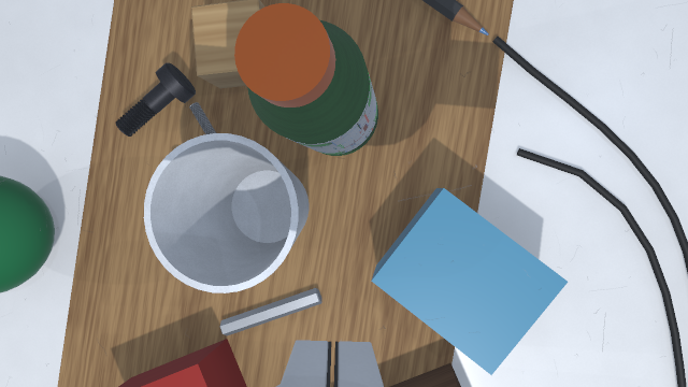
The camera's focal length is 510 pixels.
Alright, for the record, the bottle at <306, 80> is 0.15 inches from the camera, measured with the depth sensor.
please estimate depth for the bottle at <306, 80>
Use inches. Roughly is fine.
I think there's been a mix-up: it looks like 6 inches, not 0.15 inches.
